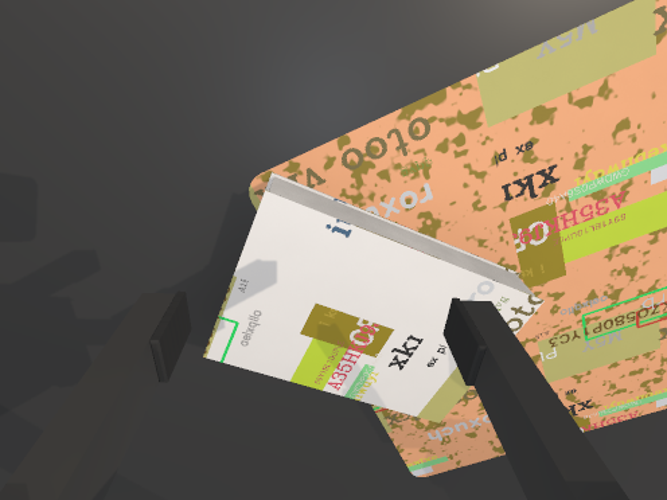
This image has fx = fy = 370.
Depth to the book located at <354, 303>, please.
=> About 211 mm
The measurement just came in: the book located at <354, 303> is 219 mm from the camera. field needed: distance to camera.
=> 219 mm
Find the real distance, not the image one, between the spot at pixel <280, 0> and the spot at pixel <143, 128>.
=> About 97 mm
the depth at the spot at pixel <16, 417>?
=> About 300 mm
